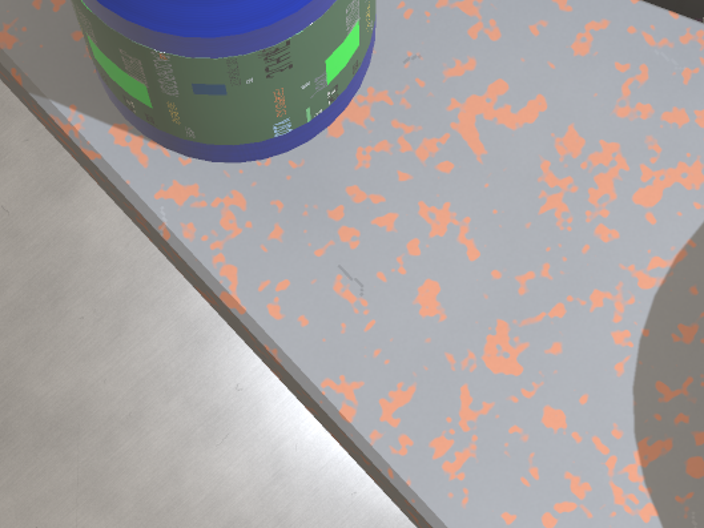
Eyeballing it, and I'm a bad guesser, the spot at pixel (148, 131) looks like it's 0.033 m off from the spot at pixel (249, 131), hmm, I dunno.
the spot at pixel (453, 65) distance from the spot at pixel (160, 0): 0.111 m
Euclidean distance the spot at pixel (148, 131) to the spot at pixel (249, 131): 0.028 m
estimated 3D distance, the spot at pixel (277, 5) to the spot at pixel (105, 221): 0.77 m
